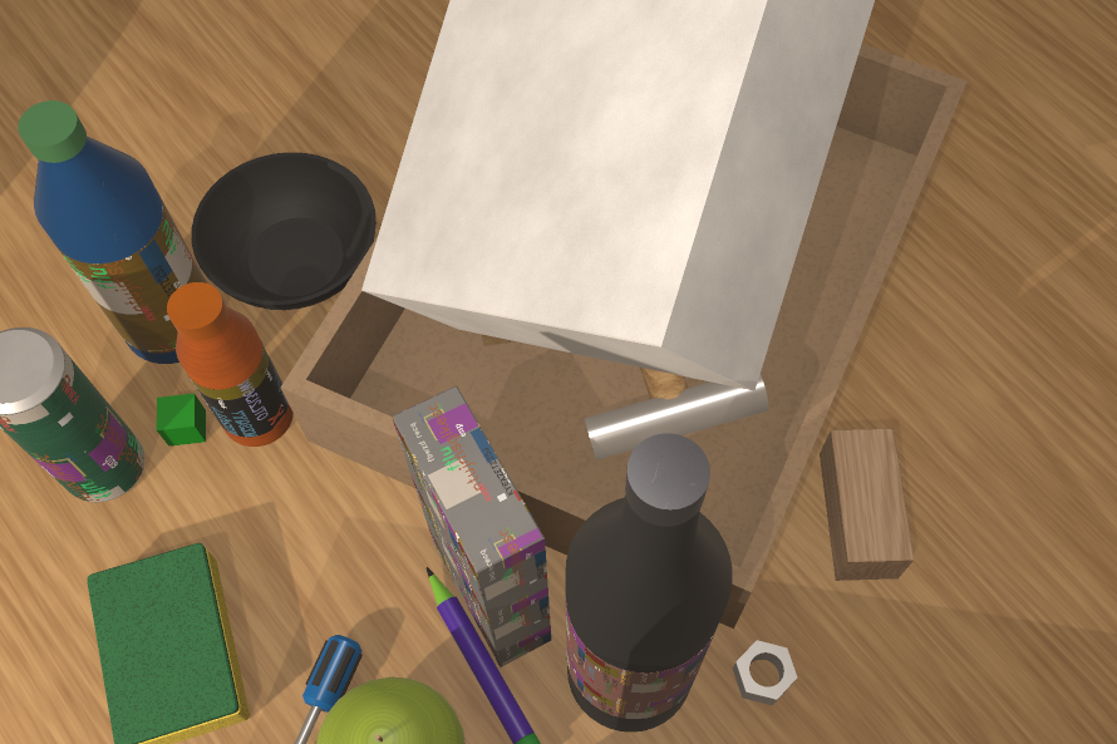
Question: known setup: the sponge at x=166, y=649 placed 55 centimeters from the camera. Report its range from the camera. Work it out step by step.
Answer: Distance from the camera ~ 55.0 cm (your figure)
No estimate is needed, so the answer is 55.0 cm.
